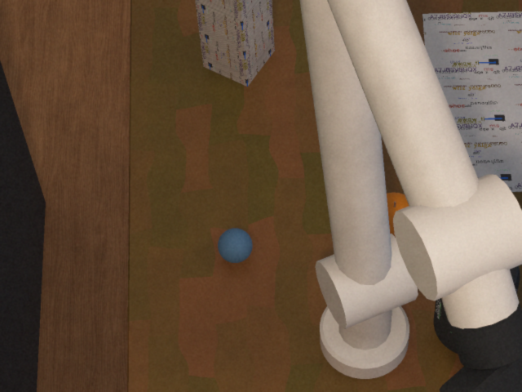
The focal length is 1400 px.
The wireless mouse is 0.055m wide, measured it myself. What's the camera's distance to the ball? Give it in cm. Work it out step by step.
Real span ≈ 4.2 cm
Edge pixels: (218, 245), (252, 245)
Span in pixels = 252 - 218 = 34 px
Distance = focal length · real span / span in pixels = 1400 · 4.2 / 34 = 172.9 cm
